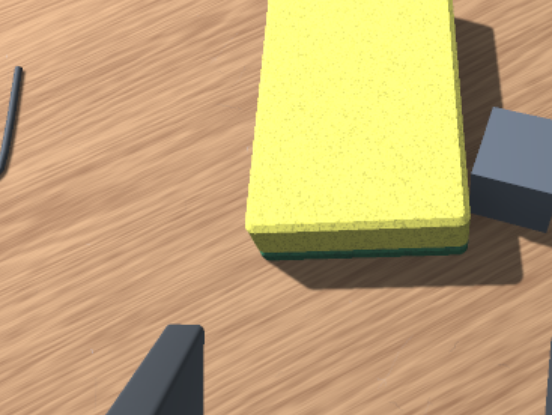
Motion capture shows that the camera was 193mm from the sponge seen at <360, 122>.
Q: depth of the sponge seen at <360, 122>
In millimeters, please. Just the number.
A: 193
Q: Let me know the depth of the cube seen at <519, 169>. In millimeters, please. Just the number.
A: 173
